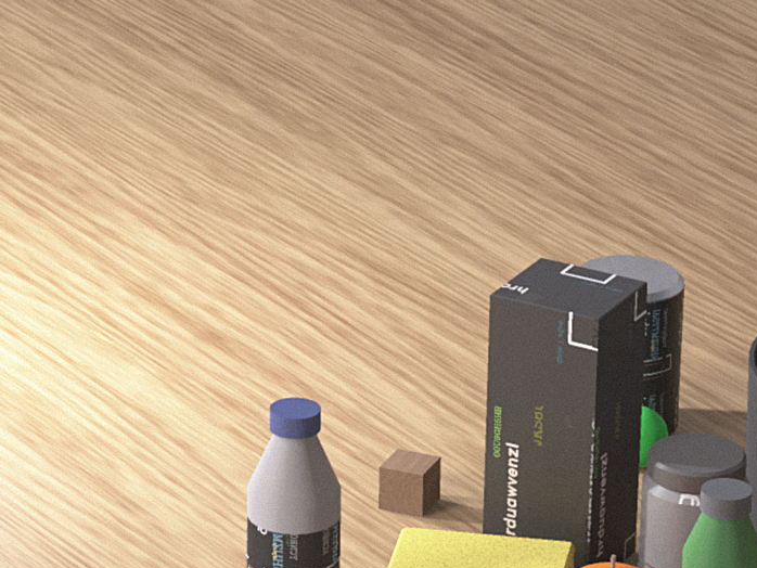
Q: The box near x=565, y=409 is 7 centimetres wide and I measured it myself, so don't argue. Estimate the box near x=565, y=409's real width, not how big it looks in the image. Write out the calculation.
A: True size = 7.0 cm (given)
So the width is 7.0 cm.
